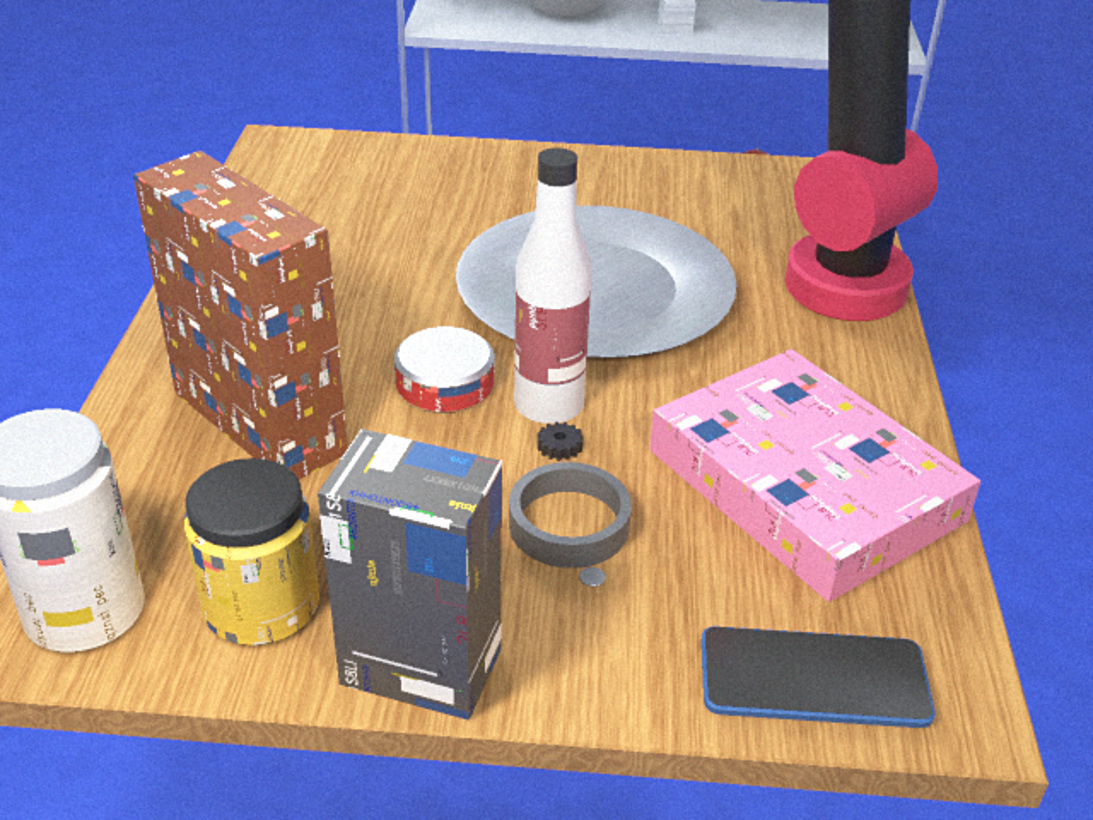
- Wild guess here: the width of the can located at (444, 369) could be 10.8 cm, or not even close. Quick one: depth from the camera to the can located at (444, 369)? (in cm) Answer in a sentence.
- I'd estimate 107.3 cm.
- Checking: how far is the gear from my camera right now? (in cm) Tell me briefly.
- Around 104 cm.
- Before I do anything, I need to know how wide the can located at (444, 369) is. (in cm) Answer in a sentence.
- I'd say 8.2 cm.
